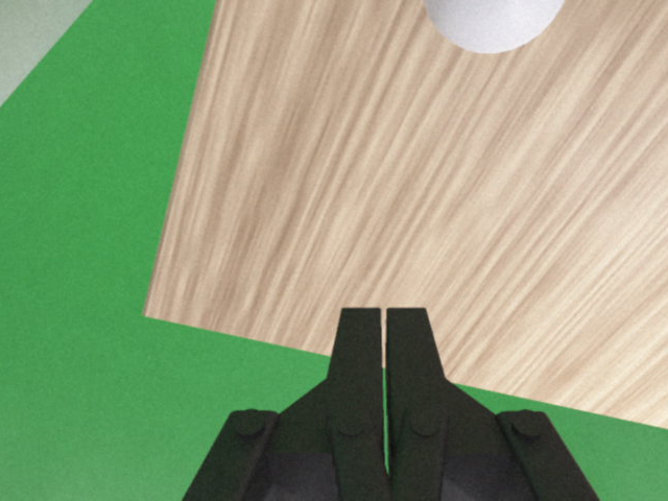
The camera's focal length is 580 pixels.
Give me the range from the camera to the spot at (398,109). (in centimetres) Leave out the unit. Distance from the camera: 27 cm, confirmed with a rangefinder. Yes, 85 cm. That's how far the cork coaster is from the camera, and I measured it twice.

27

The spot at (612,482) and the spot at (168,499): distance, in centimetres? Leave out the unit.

191.3

